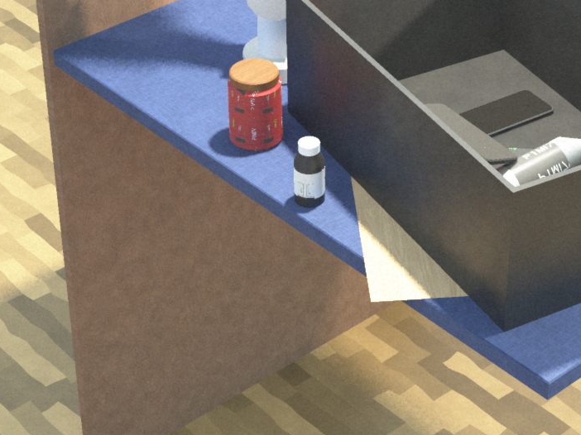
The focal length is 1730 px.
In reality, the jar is 0.08 meters wide.
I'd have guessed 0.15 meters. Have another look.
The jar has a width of 0.08 meters.
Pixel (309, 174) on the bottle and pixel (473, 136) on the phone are 0.24 meters apart.
